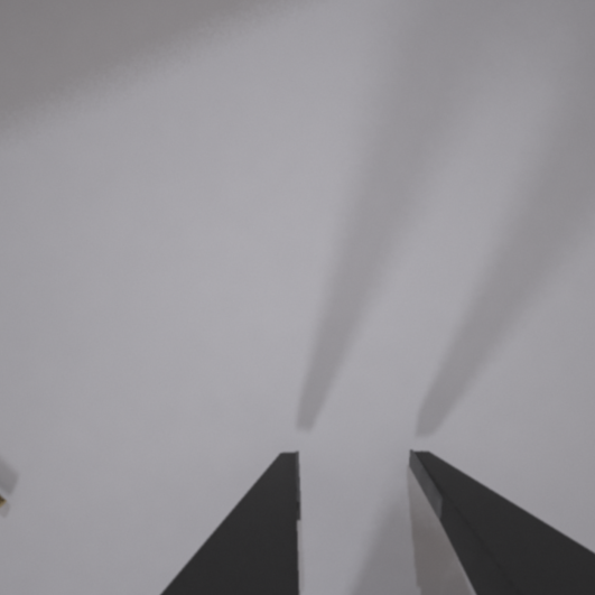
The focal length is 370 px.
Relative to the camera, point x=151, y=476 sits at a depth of 114 millimetres.
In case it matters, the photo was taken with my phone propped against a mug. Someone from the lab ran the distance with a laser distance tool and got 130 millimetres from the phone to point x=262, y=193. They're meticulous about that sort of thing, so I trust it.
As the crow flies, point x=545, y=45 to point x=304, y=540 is 195 millimetres.
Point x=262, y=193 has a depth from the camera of 130 millimetres.
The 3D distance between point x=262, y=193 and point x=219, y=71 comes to 51 millimetres.
